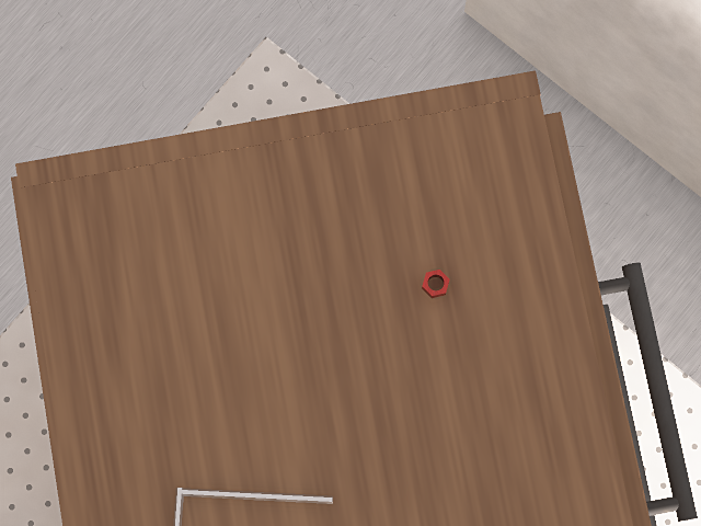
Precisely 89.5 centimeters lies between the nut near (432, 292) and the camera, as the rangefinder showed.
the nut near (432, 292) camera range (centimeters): 89.5
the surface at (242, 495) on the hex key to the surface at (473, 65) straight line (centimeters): 119.4
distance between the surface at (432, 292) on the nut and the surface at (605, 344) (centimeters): 9.8
